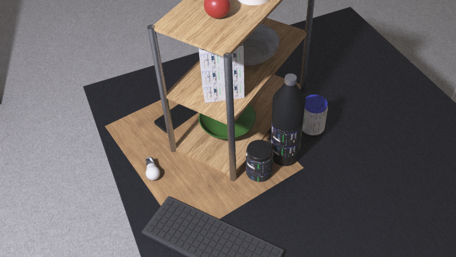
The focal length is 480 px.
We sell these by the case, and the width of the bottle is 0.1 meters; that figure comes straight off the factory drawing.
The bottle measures 0.1 meters across.
